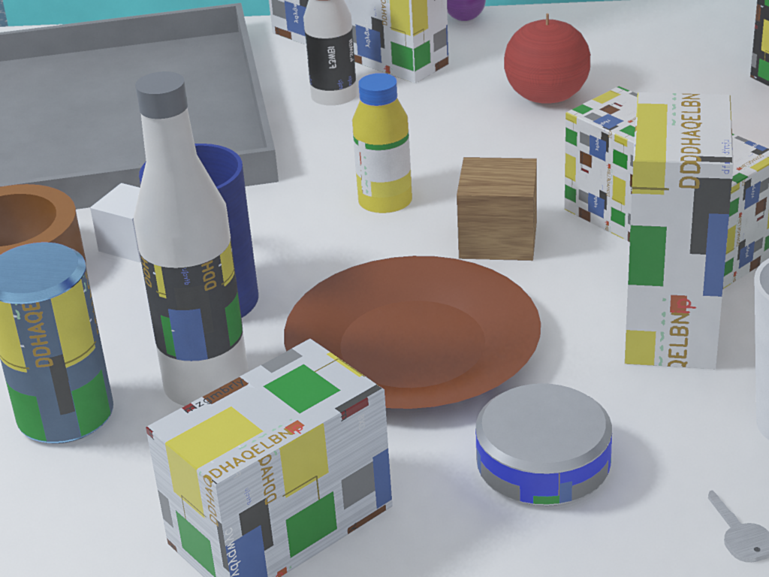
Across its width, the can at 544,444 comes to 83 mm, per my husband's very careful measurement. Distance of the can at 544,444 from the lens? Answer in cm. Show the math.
Real size ≈ 8.3 cm, as given
Endpoints: (476, 444), (611, 444)
Size in the image = 611 - 476 = 135 px
Focal length ≈ 1510 px
Depth = focal length * real size / size in the image = 1510 * 8.3 / 135 = 92.8 cm
